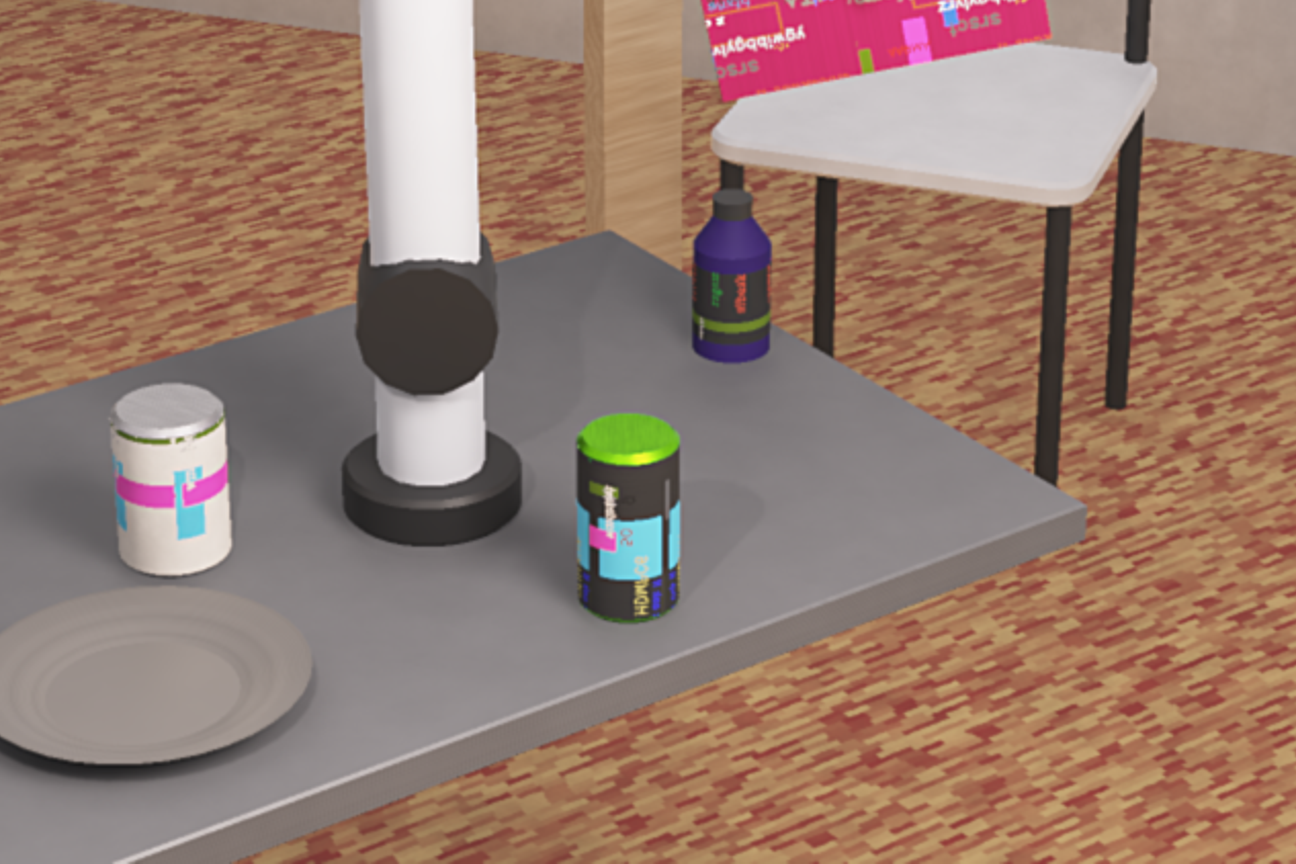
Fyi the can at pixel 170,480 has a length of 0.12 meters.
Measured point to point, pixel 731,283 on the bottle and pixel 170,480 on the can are 0.47 meters apart.
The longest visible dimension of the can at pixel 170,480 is 0.12 meters.
